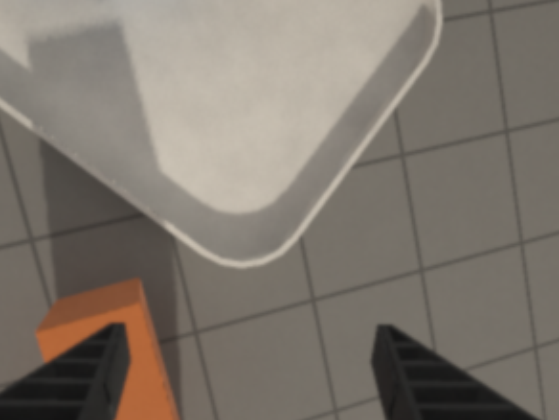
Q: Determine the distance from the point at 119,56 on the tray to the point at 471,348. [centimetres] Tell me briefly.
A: 22.1 centimeters
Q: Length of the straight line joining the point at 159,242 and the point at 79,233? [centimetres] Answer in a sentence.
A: My estimate is 3.4 centimeters.
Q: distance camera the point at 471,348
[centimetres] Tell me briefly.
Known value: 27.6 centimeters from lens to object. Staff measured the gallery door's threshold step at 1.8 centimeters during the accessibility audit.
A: 27.6 centimeters, as you mentioned.
